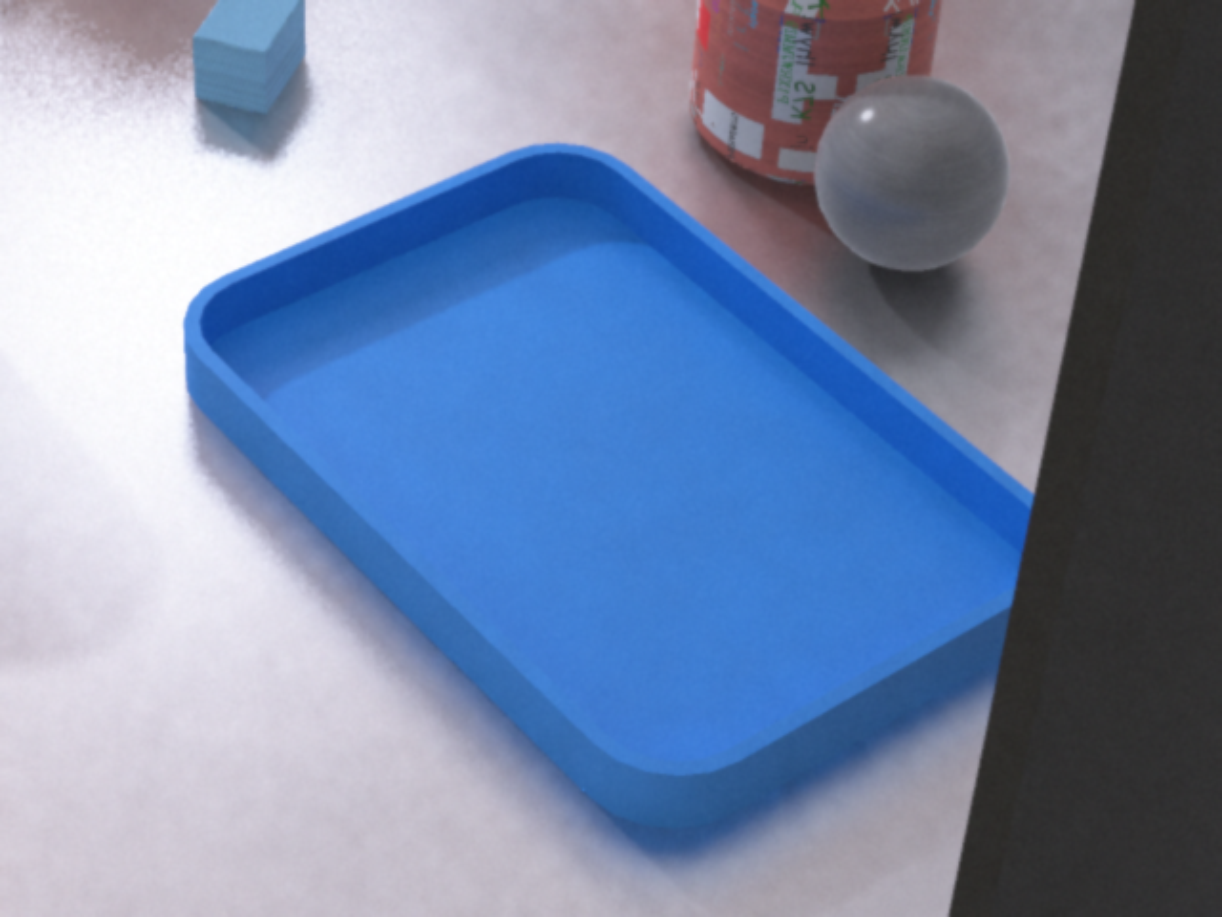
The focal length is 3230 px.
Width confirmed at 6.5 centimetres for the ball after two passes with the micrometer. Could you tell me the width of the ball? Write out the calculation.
Physical size = 6.5 cm (your figure)
There's nothing to calculate: the width is 6.5 cm.
